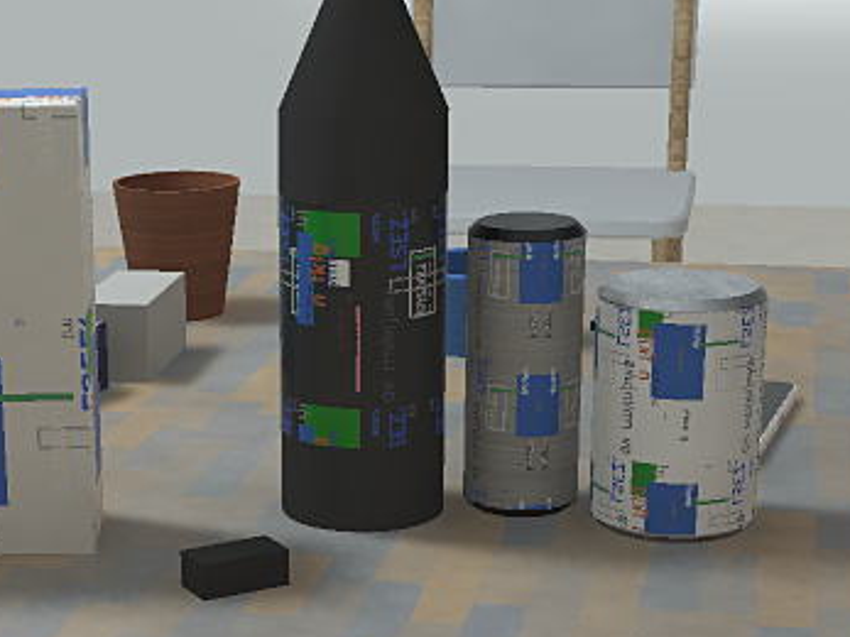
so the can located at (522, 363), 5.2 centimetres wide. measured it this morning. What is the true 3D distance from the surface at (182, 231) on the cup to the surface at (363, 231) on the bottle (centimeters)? 44.2cm
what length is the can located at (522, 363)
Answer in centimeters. 13.8cm
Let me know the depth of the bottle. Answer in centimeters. 93.6cm
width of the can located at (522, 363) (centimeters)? 5.2cm
